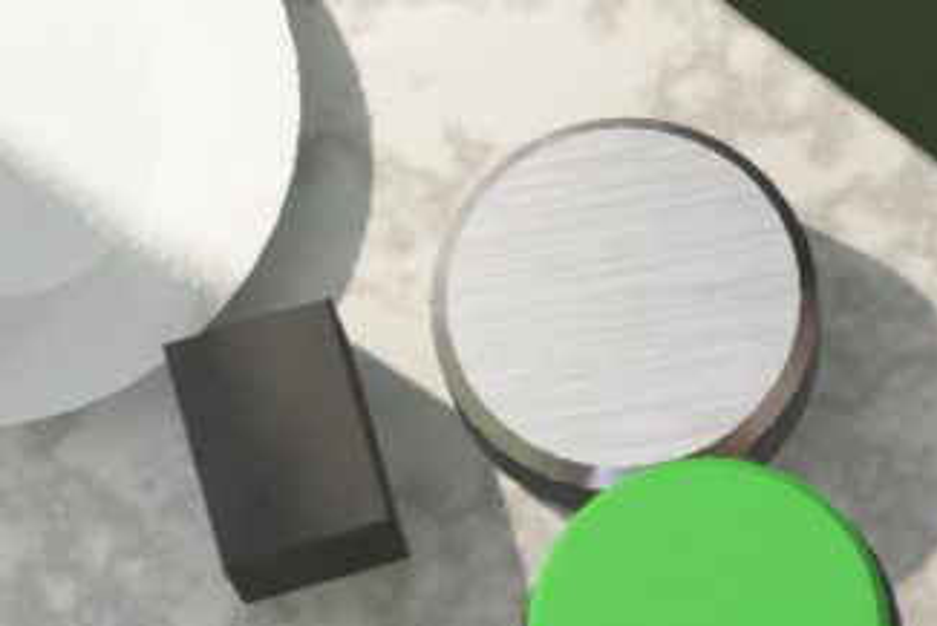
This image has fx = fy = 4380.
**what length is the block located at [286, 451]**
I'd say 5.9 cm.

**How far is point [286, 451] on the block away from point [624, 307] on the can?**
Just about 7.9 cm.

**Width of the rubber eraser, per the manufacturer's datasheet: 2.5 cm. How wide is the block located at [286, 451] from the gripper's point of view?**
Probably around 3.8 cm.

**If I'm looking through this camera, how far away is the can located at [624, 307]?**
That's 95.3 cm.

